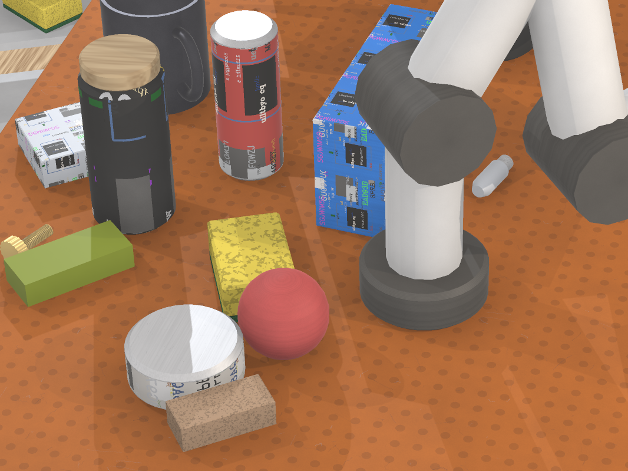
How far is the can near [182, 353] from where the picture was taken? roughly 1.49 metres
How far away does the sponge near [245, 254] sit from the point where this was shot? roughly 1.58 metres
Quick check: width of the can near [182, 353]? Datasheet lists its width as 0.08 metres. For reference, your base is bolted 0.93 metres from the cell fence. 0.08 metres
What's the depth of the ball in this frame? roughly 1.39 metres
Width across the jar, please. roughly 0.06 metres
